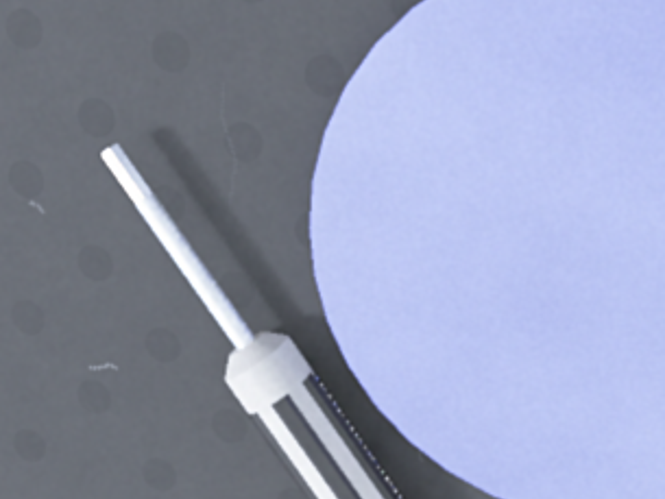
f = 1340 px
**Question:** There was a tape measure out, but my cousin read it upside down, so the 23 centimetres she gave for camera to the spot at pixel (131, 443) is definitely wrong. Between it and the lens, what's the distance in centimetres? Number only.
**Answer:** 25.2

